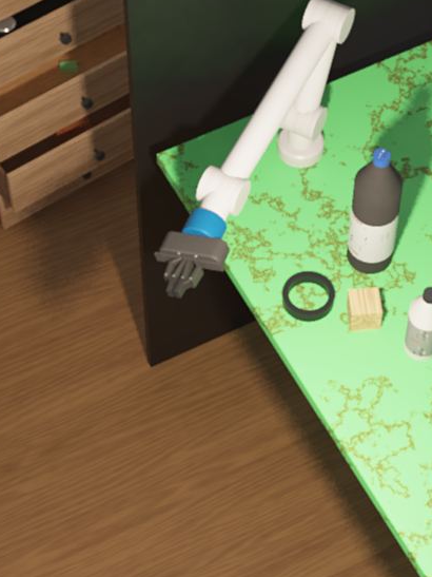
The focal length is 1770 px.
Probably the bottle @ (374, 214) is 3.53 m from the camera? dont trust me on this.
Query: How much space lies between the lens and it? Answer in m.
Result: 3.19 m
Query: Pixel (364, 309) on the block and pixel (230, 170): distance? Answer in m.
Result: 0.35 m
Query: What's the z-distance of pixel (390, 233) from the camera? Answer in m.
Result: 3.26 m
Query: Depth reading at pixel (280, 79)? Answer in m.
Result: 3.26 m
